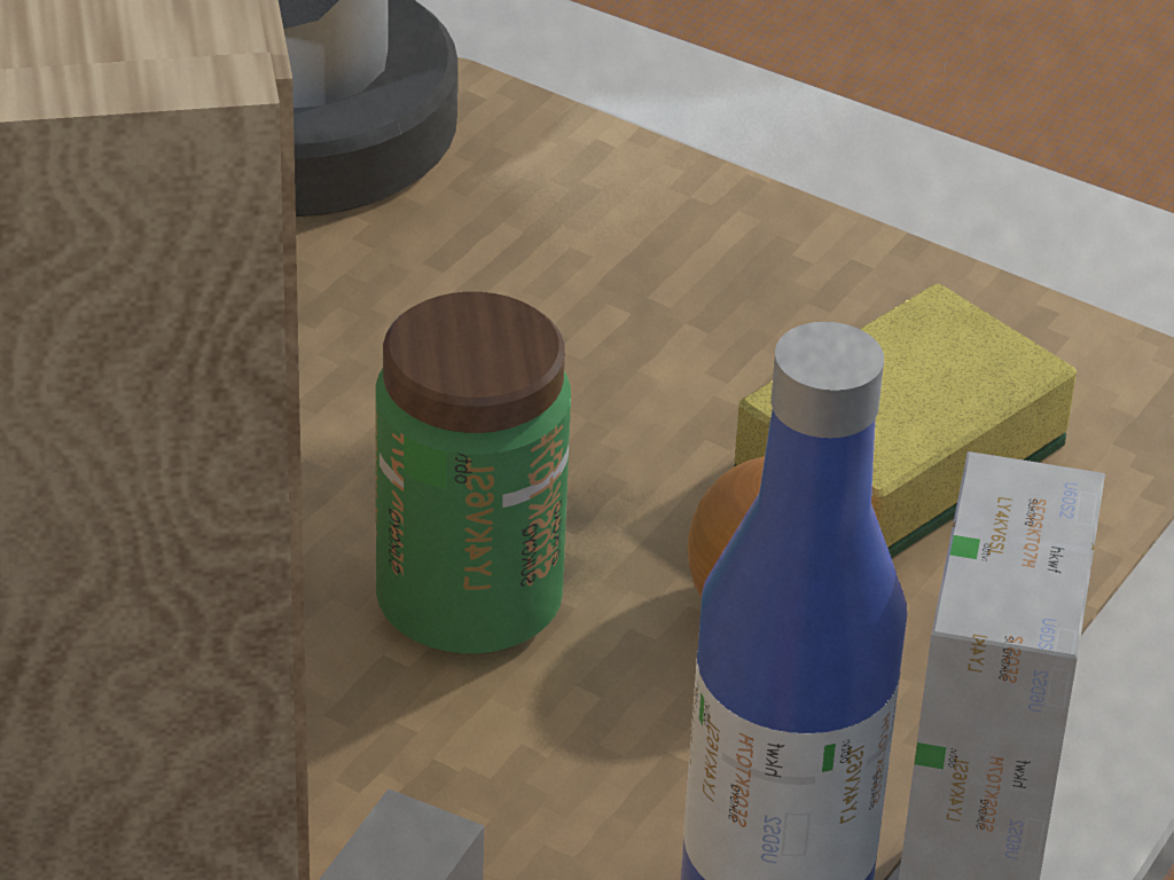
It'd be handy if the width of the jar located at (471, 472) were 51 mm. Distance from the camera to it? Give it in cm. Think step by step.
Real size: about 6.3 cm
Edges: (376, 472), (566, 472)
Size in pixels = 566 - 376 = 190 px
Focal length: about 3580 px
Depth = focal length * real size / size in pixels = 3580 * 6.3 / 190 = 118.7 cm
